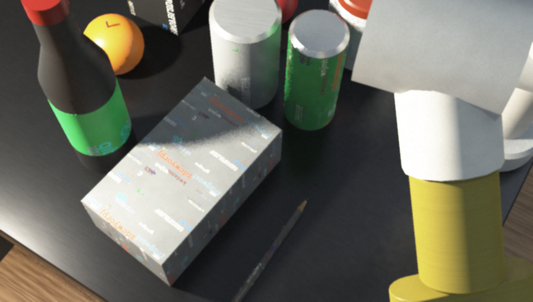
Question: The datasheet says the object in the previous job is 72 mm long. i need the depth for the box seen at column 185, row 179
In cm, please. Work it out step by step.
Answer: True span ≈ 10.8 cm
Edge pixels: (144, 138), (231, 215)
Span in pixels = sqrt((231 - 144)^2 + (215 - 138)^2) = 116 px
Focal length ≈ 660 px
Depth = focal length * true span / span in pixels = 660 * 10.8 / 116 = 61.4 cm
